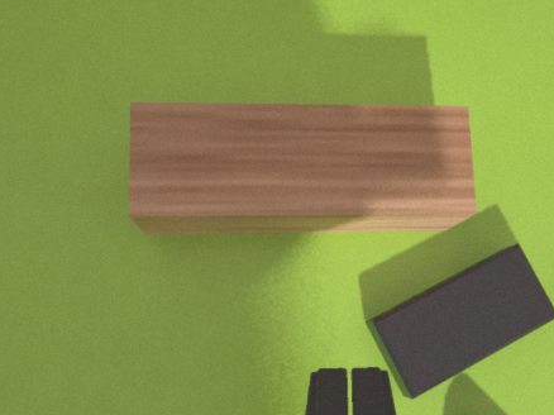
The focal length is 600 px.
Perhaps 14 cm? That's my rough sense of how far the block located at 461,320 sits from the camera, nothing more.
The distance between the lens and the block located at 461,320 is 17.7 cm.
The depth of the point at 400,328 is 17.6 cm.
